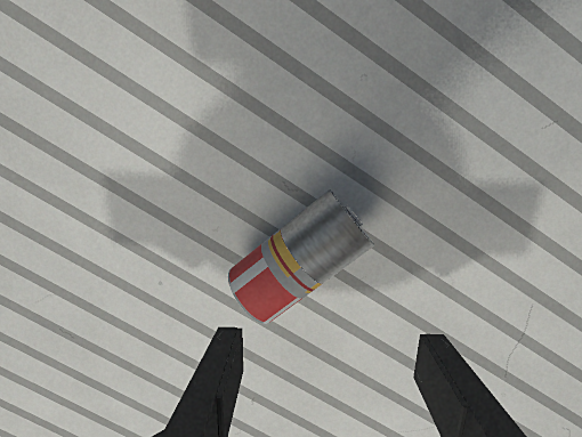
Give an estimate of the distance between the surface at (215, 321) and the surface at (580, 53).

Measured in 3D, the distance from the surface at (215, 321) to the surface at (580, 53) is 6.9 in.

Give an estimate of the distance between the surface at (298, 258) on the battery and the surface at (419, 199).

Straight-line distance, the surface at (298, 258) on the battery to the surface at (419, 199): 2.2 in.

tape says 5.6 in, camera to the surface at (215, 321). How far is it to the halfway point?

That comes to 2.8 in.

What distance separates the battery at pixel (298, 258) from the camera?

Measured from the camera, the battery at pixel (298, 258) is 4.1 in away.

